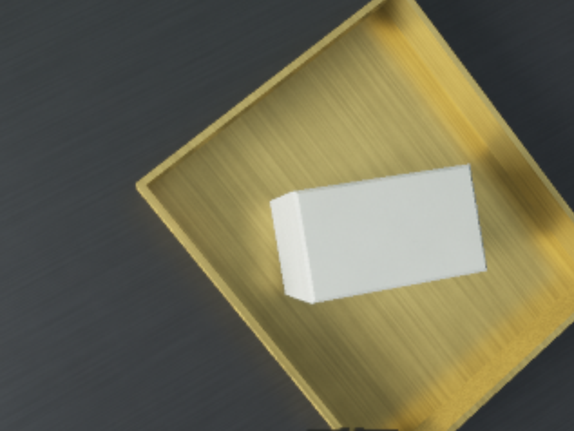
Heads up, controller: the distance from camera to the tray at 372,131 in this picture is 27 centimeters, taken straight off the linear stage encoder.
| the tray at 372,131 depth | 27 centimeters |
